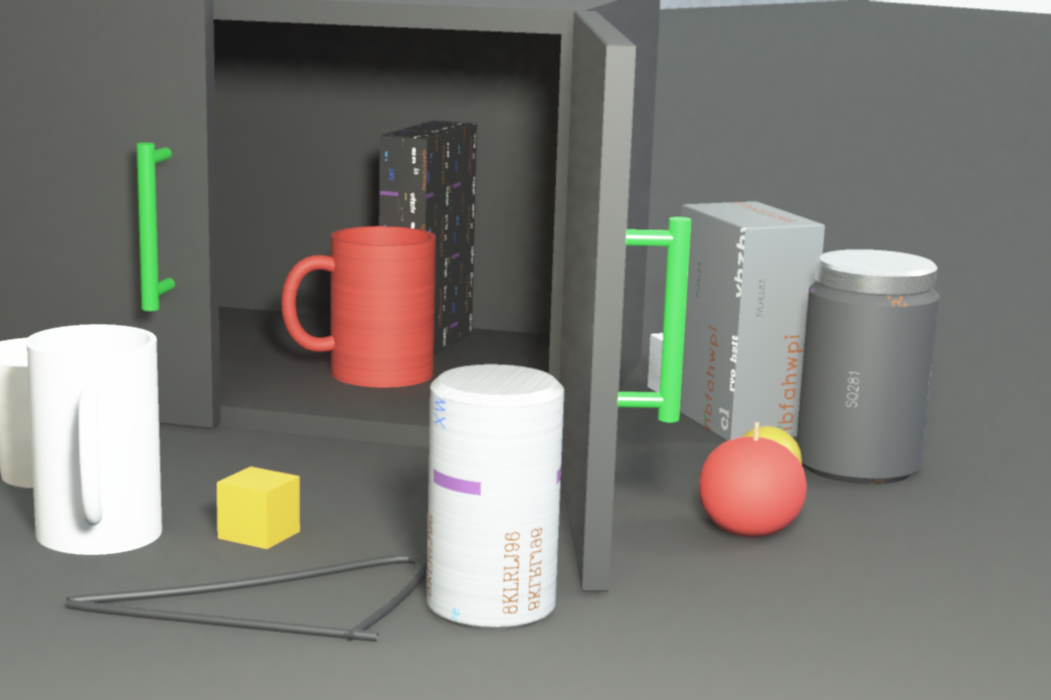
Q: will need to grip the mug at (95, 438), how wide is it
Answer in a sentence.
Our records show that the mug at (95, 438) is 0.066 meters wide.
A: It's 0.066 meters.
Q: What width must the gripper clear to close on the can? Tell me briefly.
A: 0.062 meters wide.
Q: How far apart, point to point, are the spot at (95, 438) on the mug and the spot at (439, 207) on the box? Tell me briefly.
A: 0.449 meters
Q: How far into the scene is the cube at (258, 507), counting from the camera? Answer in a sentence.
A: It's 0.964 meters away.
